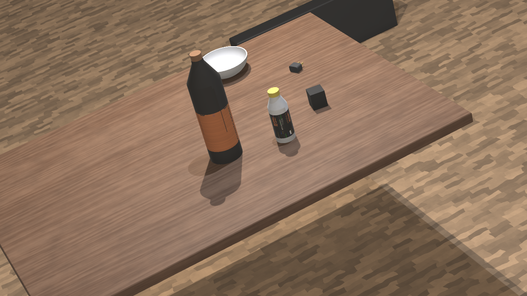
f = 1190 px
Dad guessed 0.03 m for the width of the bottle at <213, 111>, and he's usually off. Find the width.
Approx. 0.09 m.

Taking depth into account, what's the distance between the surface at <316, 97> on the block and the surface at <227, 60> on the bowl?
Approx. 0.45 m.

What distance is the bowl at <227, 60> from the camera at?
Approx. 3.54 m.

